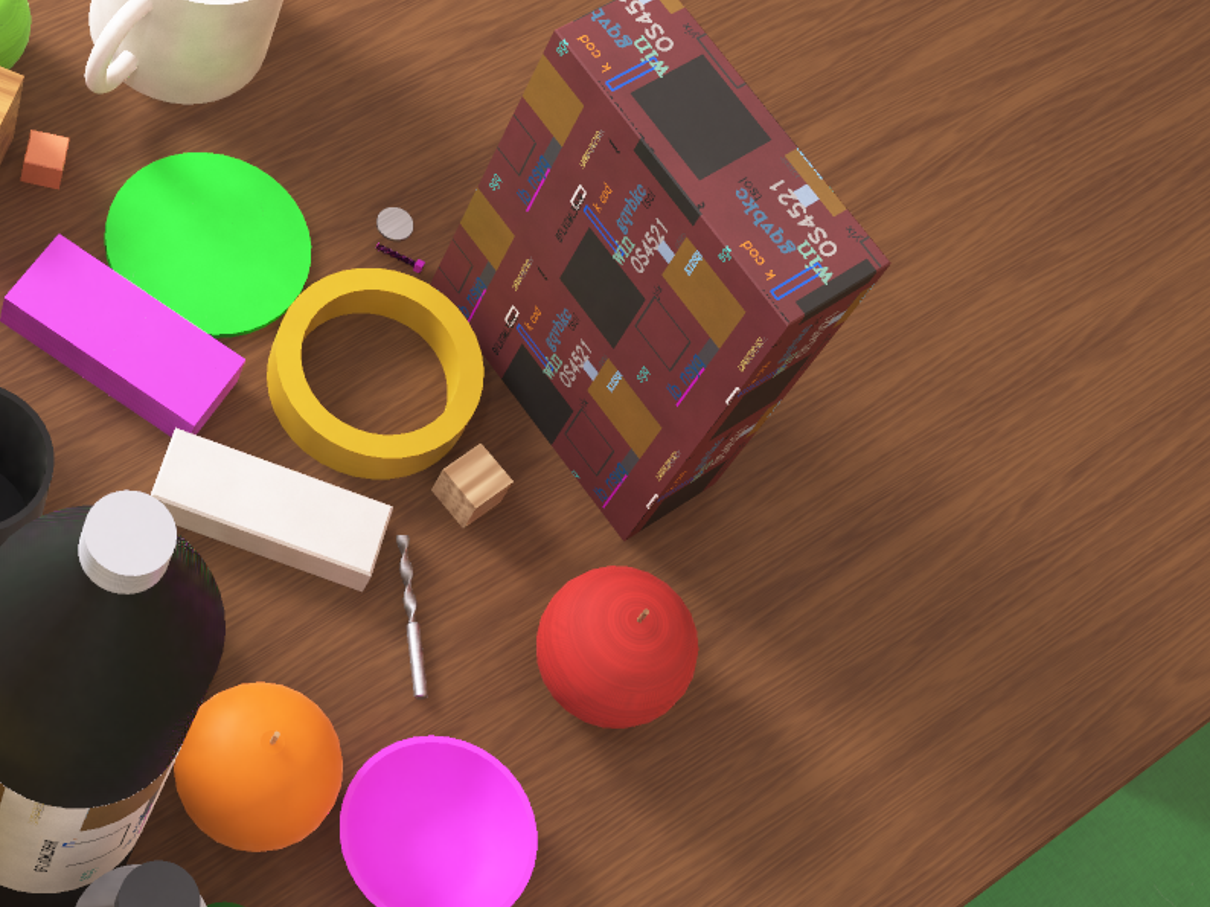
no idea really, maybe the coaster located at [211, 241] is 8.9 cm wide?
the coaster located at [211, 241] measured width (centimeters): 9.8
